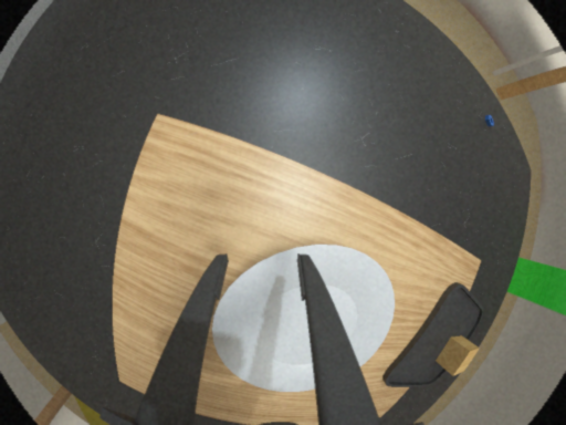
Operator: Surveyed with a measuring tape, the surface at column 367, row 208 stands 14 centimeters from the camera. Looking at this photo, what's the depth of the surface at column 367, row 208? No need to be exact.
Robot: 14 centimeters
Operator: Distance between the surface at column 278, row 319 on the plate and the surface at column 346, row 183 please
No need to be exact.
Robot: roughly 11 centimeters
